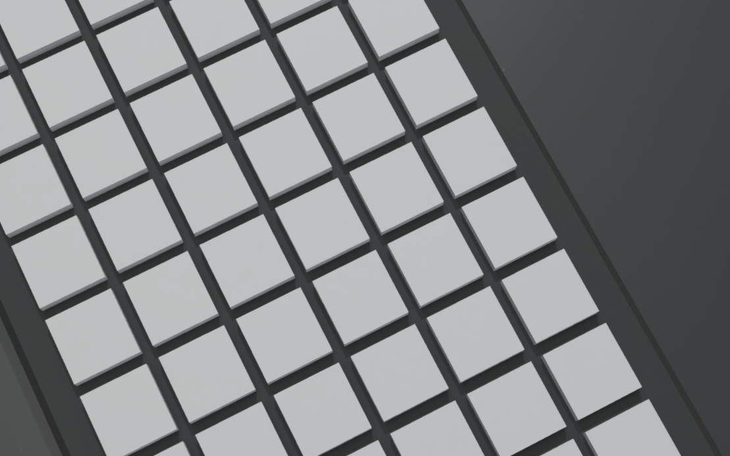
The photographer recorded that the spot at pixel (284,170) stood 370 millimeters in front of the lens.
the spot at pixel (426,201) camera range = 368 millimeters
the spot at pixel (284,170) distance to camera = 370 millimeters
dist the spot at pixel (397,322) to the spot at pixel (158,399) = 75 millimeters
